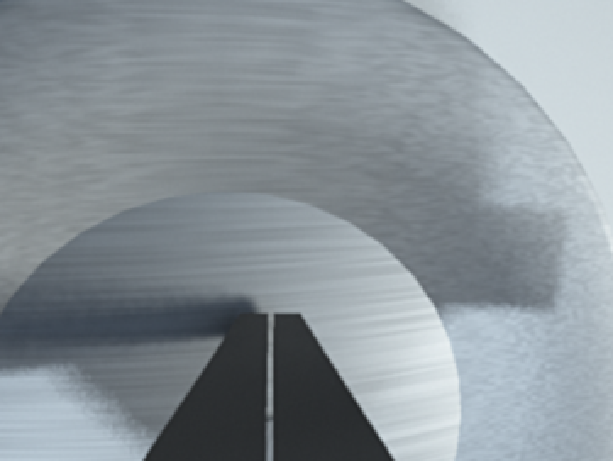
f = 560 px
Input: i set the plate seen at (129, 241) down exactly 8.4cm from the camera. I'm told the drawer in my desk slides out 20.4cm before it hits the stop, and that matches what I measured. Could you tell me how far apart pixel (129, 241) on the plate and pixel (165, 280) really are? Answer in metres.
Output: ~0.008 metres
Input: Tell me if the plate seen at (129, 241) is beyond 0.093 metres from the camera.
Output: no
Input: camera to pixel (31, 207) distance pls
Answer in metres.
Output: ~0.077 metres
